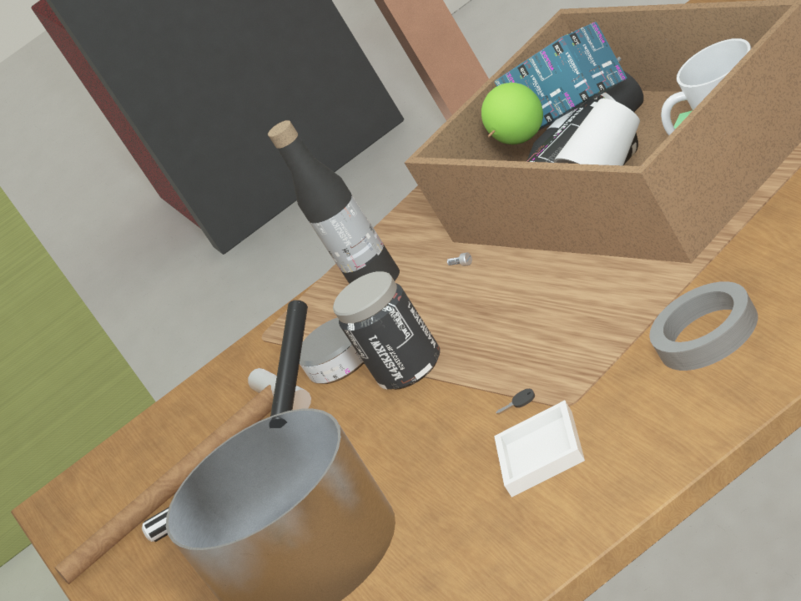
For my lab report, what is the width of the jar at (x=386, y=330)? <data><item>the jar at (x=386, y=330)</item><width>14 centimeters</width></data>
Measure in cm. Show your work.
True span ~ 14.0 cm (your figure)
So the width is 14.0 cm.
